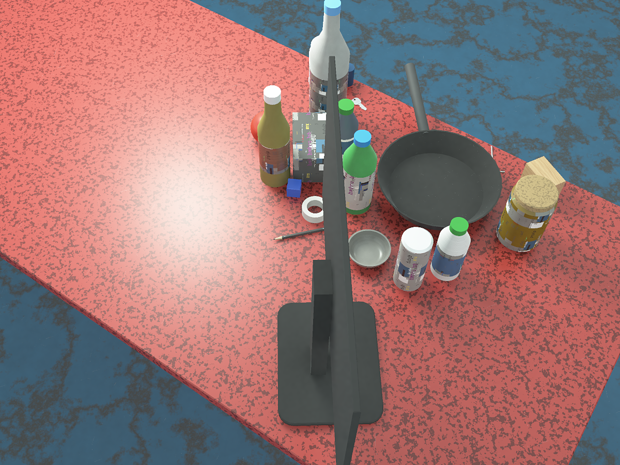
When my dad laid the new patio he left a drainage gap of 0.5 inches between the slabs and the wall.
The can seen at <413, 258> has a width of 2 inches.
